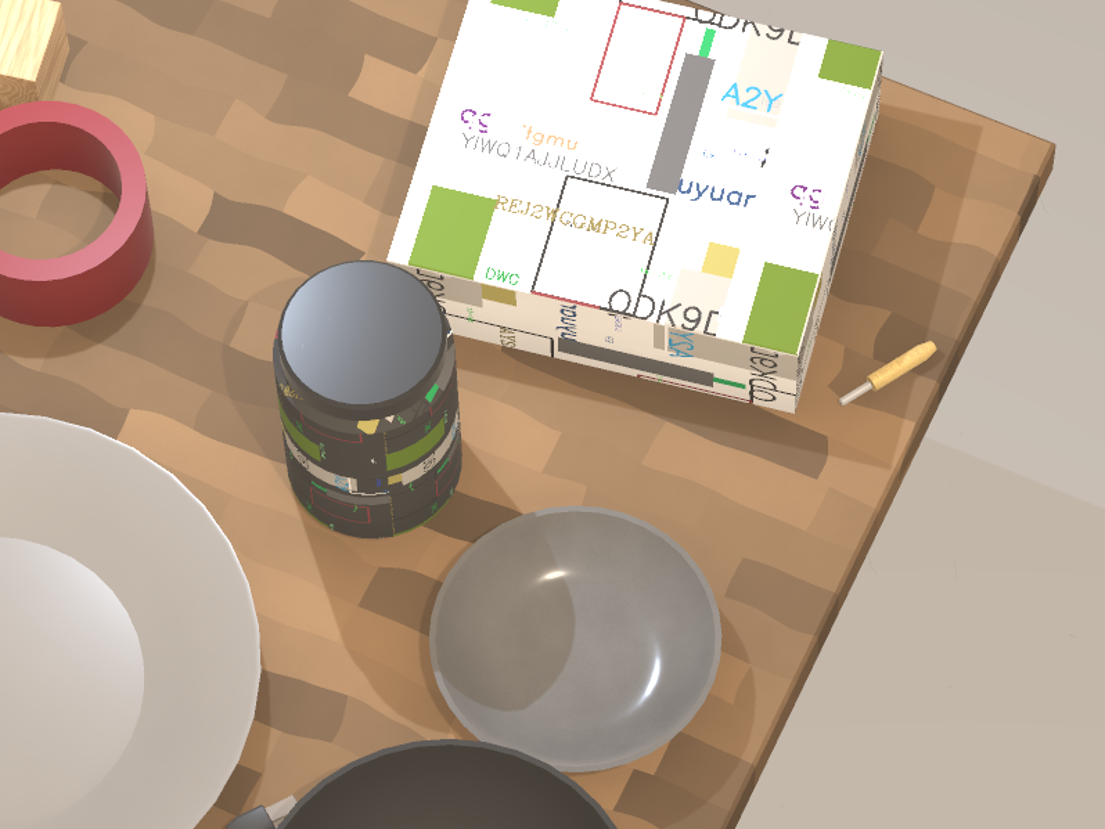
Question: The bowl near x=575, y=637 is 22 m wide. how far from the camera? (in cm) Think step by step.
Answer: 22 m can't be right, so I'll go by the picture.
True size ≈ 13.6 cm
Endpoints: (442, 585), (710, 686)
Size in the image = √((710 - 442)² + (686 - 585)²) = 286 px
Focal length ≈ 5620 px
Depth = focal length · true size / size in the image = 5620 · 13.6 / 286 = 267.2 cm
